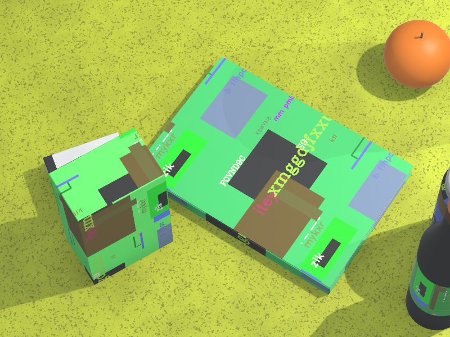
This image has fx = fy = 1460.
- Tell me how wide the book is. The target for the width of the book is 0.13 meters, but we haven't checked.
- 0.17 meters
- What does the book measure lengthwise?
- 0.25 meters
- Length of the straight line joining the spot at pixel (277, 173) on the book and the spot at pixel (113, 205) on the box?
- 0.23 meters
